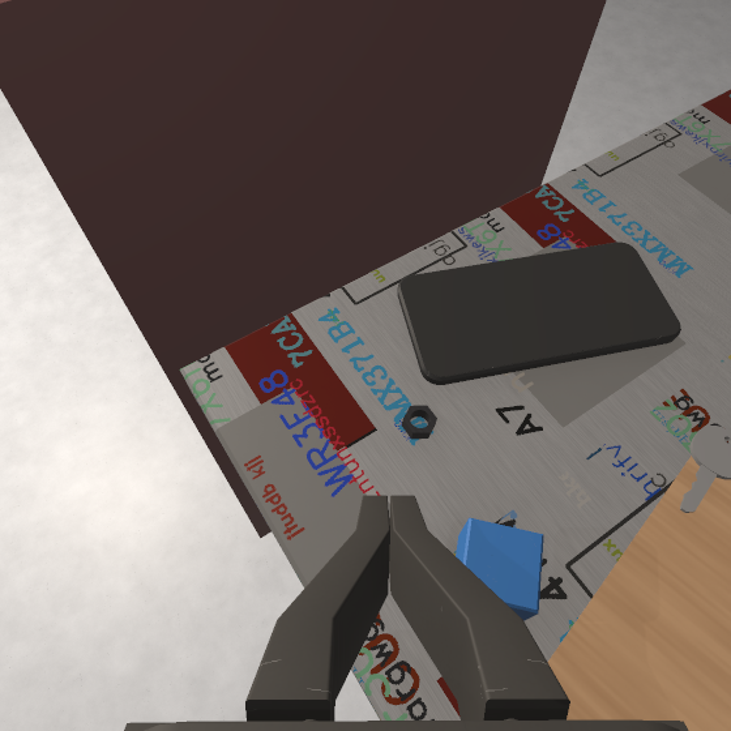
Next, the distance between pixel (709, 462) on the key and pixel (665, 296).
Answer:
11.2 centimeters
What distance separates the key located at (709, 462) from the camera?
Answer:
30.1 centimeters
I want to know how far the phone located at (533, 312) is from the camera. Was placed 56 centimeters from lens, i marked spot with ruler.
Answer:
56 centimeters
